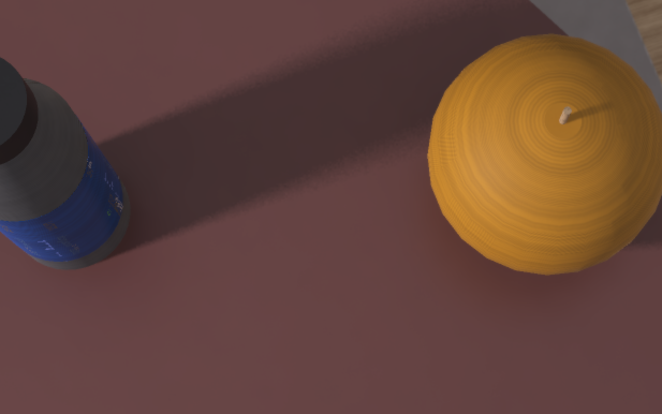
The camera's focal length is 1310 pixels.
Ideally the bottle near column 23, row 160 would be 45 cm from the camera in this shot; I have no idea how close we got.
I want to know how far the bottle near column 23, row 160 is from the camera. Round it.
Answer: 38 cm.
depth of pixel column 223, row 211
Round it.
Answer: 49 cm.
